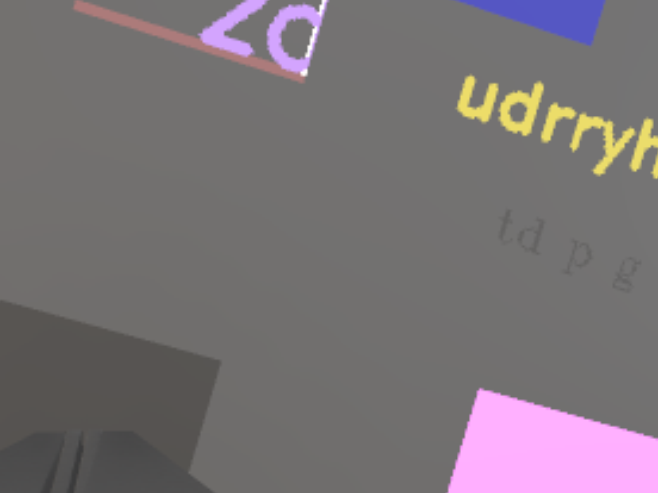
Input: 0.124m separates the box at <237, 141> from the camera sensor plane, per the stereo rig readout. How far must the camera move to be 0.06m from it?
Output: 0.064m
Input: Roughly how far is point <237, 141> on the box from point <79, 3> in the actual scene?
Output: 0.027m
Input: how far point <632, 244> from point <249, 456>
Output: 0.061m
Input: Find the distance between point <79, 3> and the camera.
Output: 0.119m
